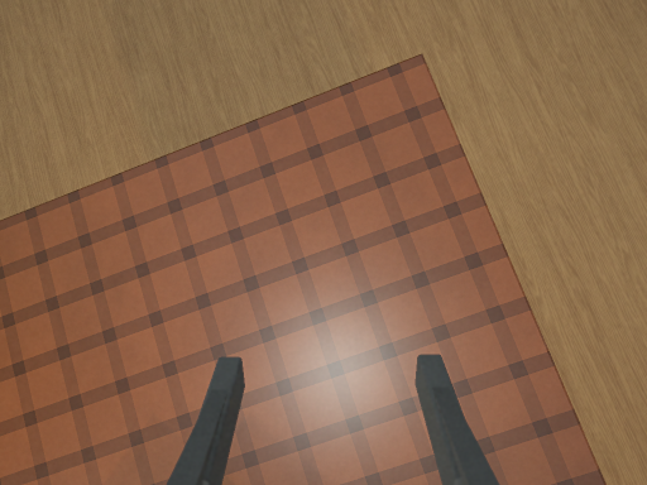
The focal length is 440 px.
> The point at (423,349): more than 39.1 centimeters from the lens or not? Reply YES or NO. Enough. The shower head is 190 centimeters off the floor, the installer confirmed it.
NO
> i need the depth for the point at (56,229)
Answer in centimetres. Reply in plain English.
The distance between the lens and the point at (56,229) is 33.8 centimeters.
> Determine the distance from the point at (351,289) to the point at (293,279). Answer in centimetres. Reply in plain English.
A straight line from the point at (351,289) to the point at (293,279) would be 4.2 centimeters long.
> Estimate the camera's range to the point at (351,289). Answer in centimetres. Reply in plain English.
Along the camera's viewing axis, the point at (351,289) is 30.4 centimeters out.
